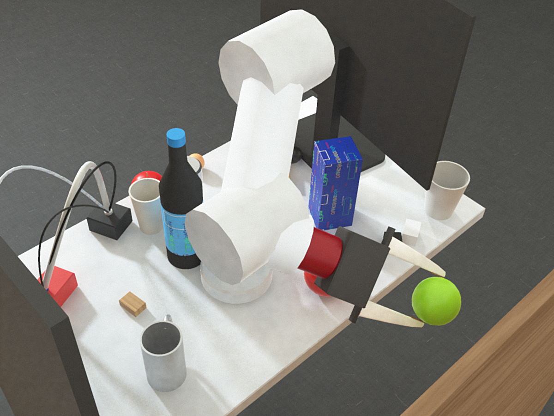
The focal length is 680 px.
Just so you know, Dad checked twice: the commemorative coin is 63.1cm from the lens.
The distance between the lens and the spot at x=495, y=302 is 215.1cm.
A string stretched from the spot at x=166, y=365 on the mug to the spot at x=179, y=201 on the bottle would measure 27.9cm.
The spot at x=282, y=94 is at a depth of 83.5cm.
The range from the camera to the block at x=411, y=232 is 135cm.
